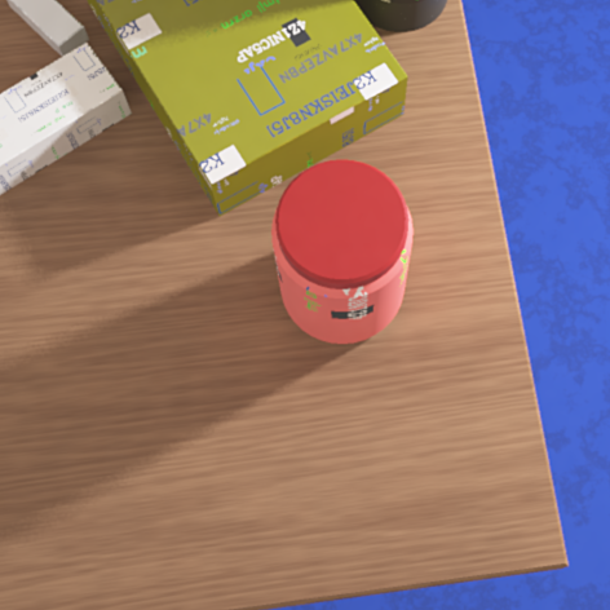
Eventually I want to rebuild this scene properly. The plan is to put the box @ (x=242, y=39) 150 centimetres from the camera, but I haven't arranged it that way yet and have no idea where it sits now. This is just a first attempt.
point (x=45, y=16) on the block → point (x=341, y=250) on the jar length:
33 centimetres.
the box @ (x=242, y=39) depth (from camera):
76 centimetres.
